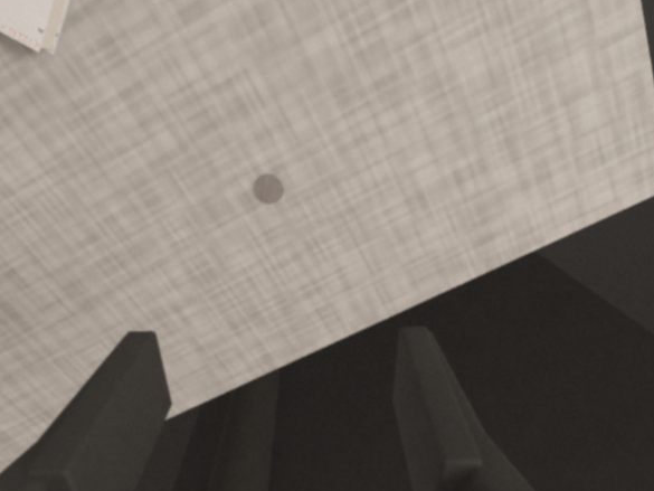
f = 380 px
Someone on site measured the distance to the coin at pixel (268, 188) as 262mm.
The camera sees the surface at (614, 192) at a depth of 278mm.
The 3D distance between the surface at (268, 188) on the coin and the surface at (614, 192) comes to 254mm.
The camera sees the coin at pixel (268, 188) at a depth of 262mm.
